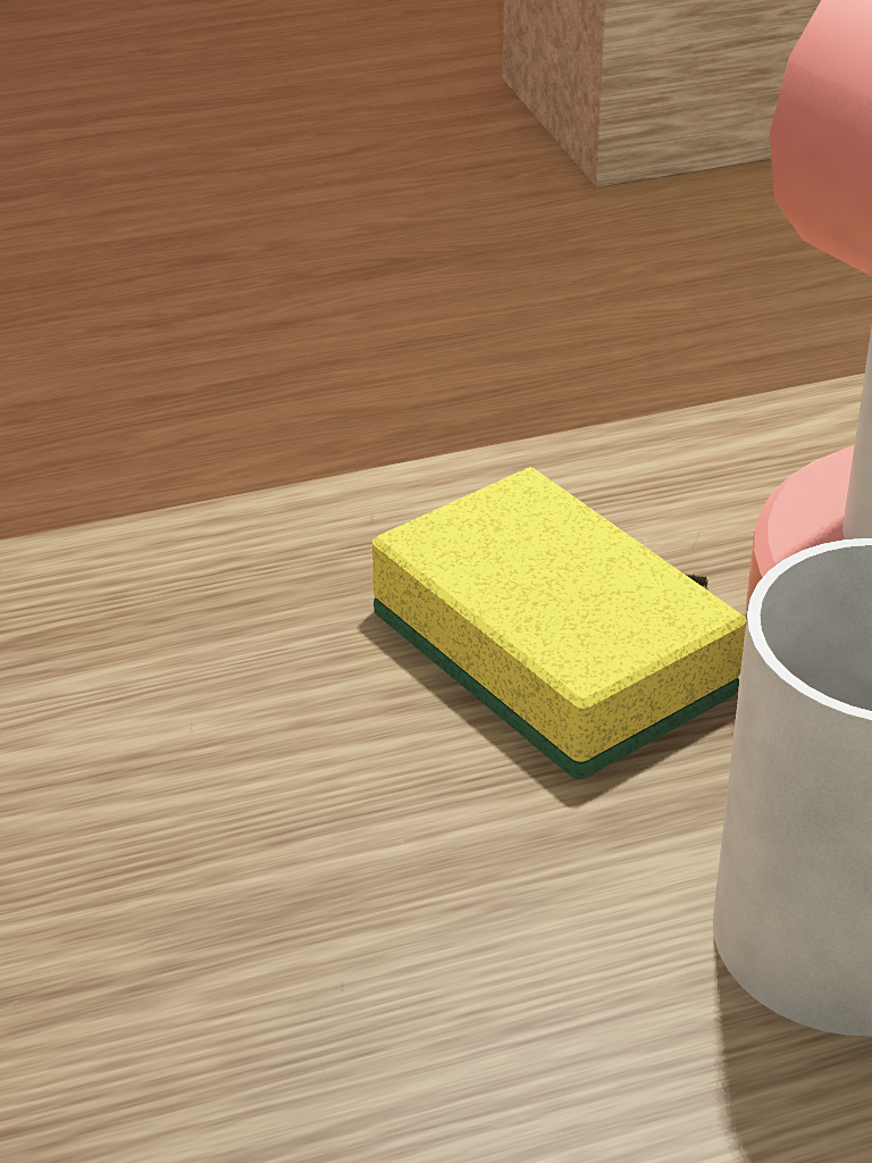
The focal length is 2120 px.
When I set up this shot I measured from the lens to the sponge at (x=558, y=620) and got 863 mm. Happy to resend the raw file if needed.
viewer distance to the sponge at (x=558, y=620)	863 mm
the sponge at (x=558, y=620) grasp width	98 mm
